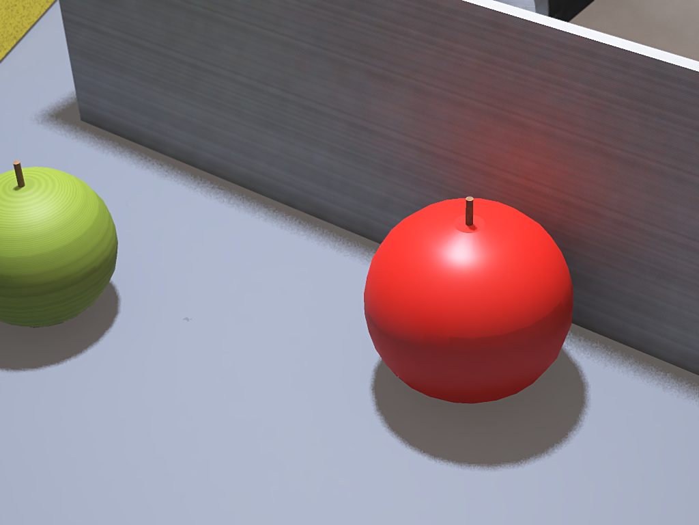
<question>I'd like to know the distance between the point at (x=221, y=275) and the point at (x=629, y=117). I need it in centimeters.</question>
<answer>18 centimetres</answer>
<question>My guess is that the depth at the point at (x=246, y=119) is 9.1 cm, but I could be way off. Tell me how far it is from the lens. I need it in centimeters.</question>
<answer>58.8 centimetres</answer>
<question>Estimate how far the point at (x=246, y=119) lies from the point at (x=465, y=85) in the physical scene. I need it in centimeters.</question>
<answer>11.7 centimetres</answer>
